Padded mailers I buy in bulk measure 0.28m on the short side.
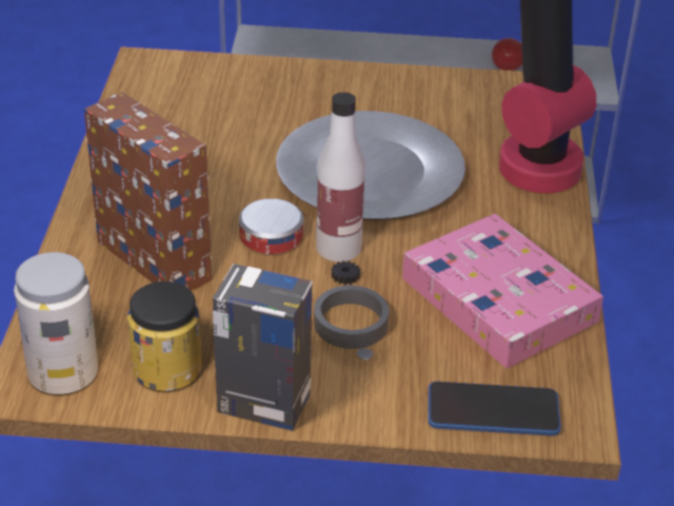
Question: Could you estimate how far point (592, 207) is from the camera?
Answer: 3.31m

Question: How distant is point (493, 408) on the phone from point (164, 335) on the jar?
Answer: 0.38m

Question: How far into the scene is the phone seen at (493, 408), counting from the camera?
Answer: 1.57m

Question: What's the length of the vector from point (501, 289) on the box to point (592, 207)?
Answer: 1.68m

